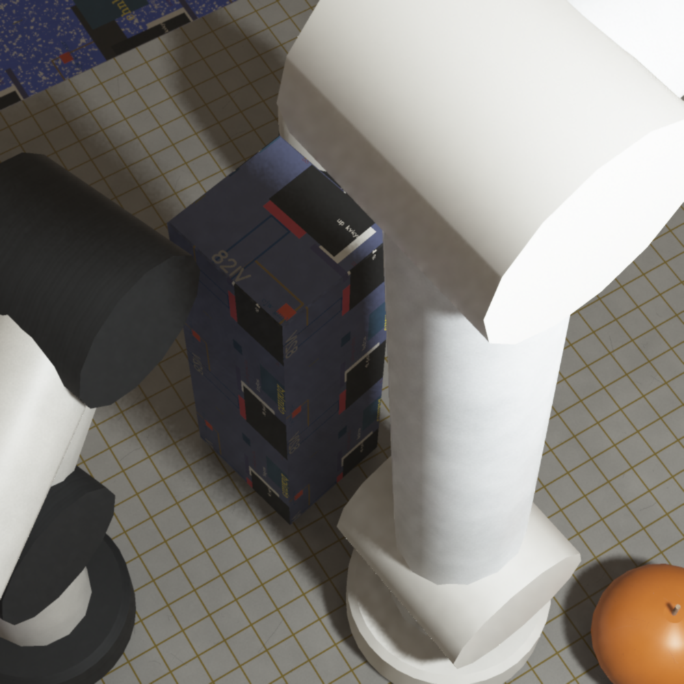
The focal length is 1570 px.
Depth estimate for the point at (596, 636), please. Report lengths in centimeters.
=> The camera is 80.2 cm from the point at (596, 636).
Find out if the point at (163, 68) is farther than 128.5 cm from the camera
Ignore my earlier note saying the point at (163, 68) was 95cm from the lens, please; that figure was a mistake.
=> No.
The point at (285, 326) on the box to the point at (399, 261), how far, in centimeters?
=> ~20.2 cm
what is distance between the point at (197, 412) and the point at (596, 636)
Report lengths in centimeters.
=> Just about 24.4 cm.
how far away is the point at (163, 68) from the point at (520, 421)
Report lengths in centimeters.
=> I get 53.4 cm.
